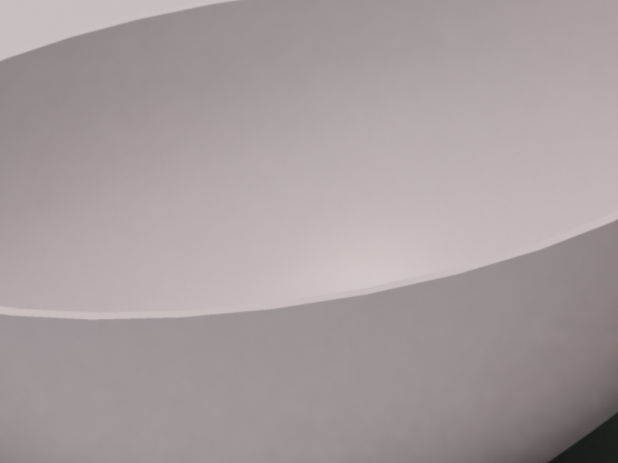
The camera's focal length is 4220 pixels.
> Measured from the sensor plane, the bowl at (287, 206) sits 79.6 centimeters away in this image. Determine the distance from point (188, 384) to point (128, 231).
It comes to 14.1 centimeters.
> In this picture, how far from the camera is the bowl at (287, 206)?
Using the given value, 79.6 centimeters.
